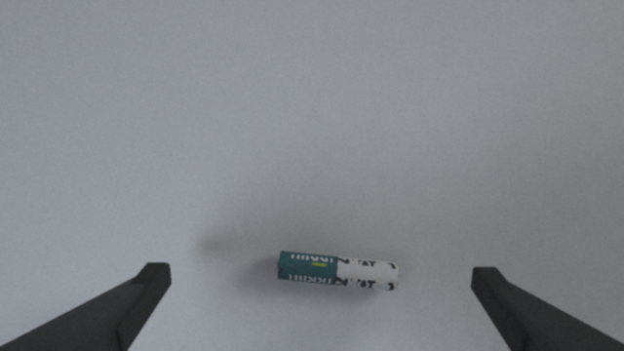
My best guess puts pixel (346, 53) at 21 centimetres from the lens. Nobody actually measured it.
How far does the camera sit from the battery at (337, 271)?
About 15.2 centimetres
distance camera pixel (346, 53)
About 17.1 centimetres
